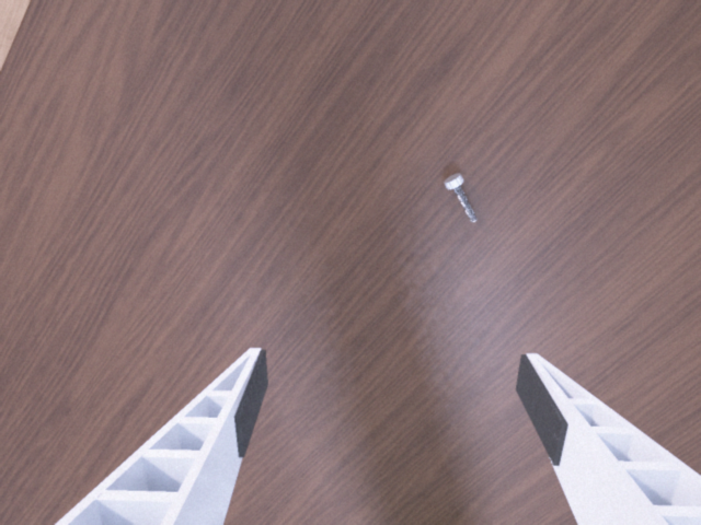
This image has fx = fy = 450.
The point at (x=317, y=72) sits 27.8 cm from the camera.
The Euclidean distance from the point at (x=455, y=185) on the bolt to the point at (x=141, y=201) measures 21.4 cm.
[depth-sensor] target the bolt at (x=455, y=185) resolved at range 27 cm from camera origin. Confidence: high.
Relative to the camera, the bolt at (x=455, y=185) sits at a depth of 27 cm.
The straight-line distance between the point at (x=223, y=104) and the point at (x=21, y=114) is 12.1 cm.
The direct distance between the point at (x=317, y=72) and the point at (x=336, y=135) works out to 3.6 cm.
